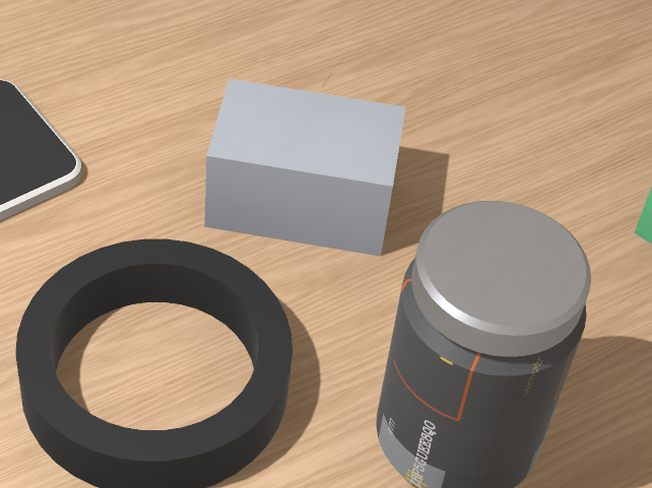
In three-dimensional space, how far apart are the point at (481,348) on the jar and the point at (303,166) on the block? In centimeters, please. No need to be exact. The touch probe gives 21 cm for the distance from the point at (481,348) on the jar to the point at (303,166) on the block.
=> 21
